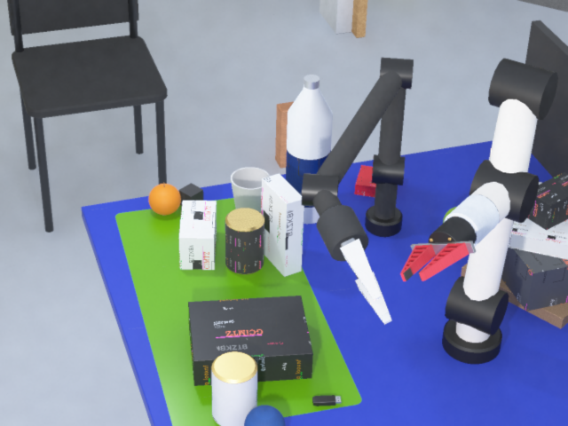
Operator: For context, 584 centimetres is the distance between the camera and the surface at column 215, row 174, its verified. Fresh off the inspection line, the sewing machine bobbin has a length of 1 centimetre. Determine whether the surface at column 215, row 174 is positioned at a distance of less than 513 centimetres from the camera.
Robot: No
